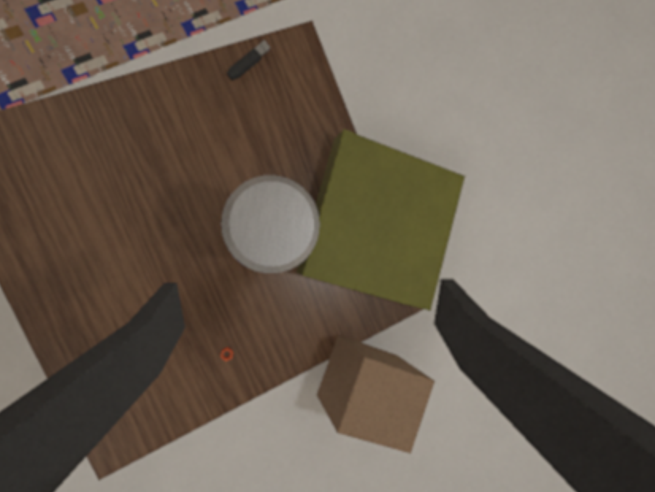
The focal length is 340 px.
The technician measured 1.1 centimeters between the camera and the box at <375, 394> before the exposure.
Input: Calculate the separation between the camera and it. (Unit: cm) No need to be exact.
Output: About 27 centimeters, going by the photo. Is 1.1 centimeters a typo?
